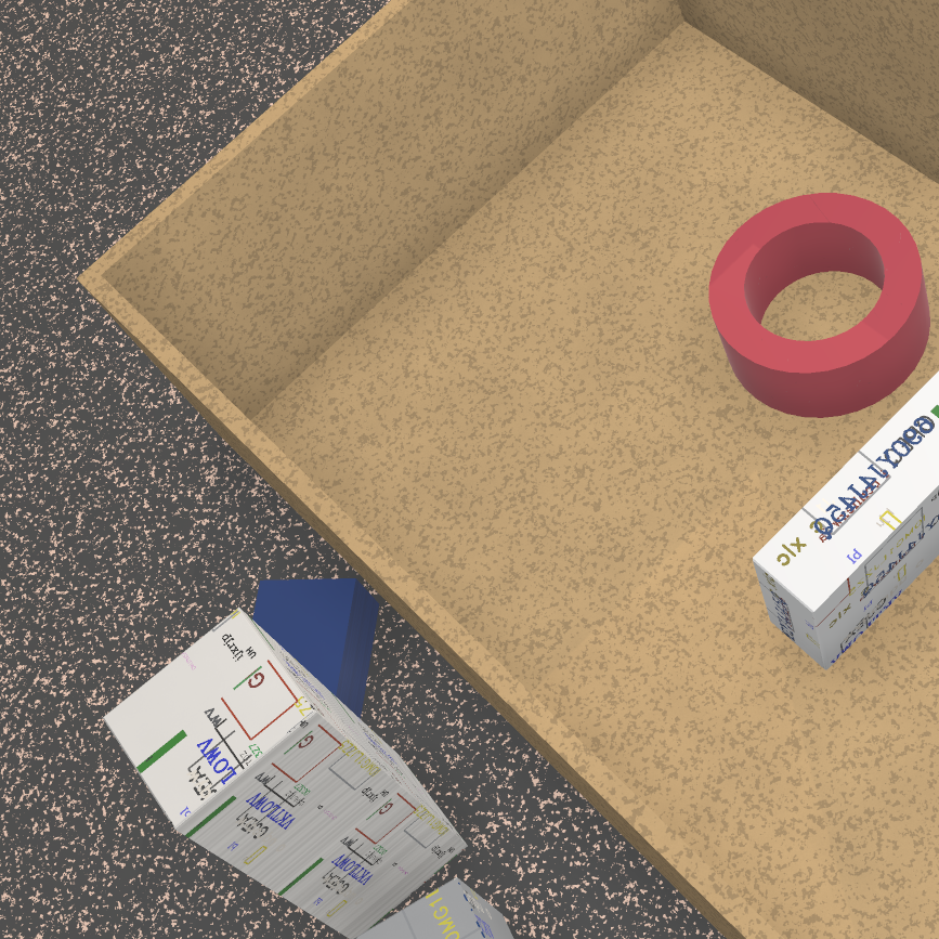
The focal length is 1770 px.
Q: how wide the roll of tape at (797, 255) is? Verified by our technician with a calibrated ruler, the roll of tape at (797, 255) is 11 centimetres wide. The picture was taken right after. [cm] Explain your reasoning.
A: Physical span = 11.0 cm (your figure)
Answer: 11.0 cm
